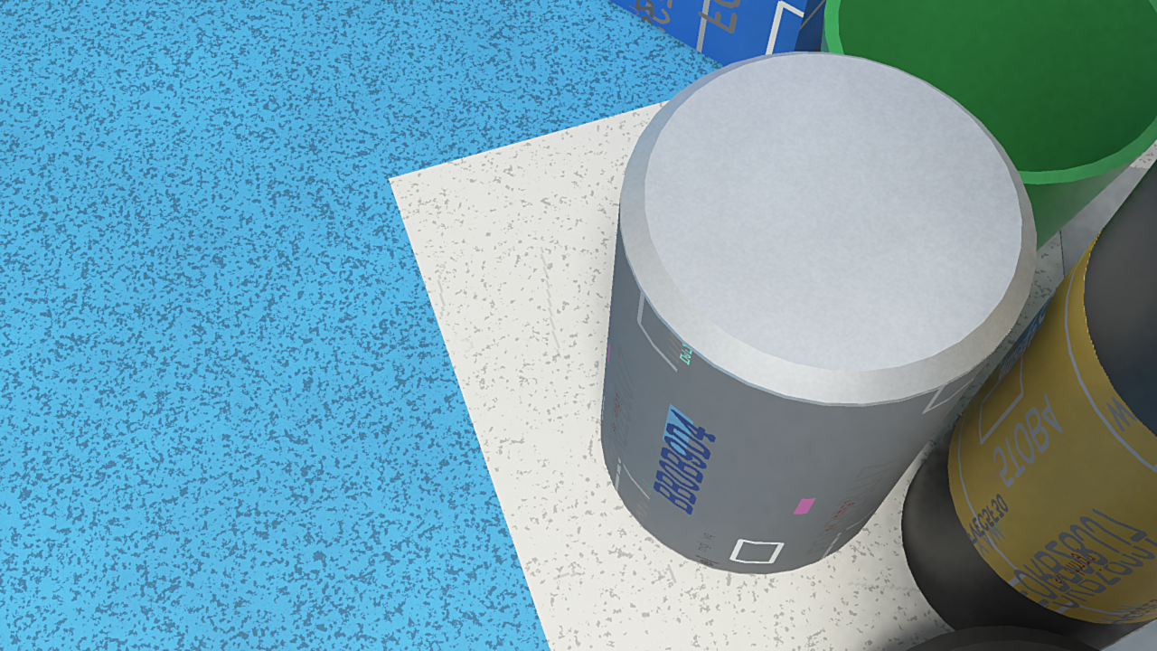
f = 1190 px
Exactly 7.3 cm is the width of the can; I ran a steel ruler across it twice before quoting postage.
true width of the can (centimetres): 7.3
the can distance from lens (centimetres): 19.9
